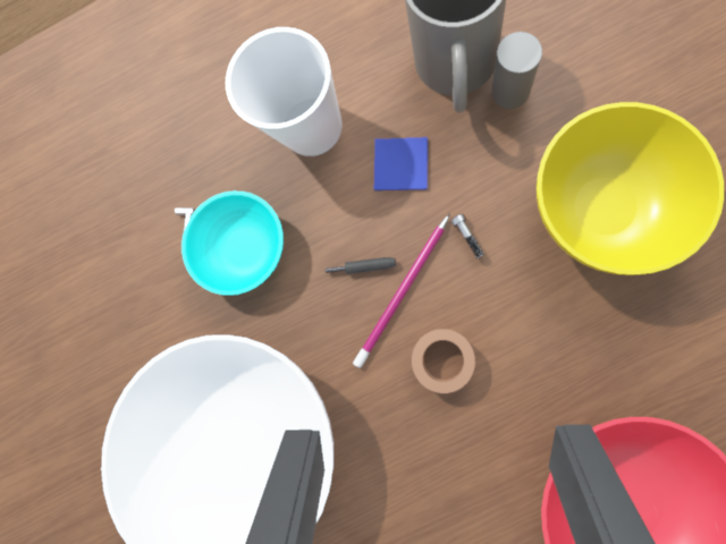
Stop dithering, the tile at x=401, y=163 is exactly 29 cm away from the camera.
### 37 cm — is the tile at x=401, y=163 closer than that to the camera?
yes

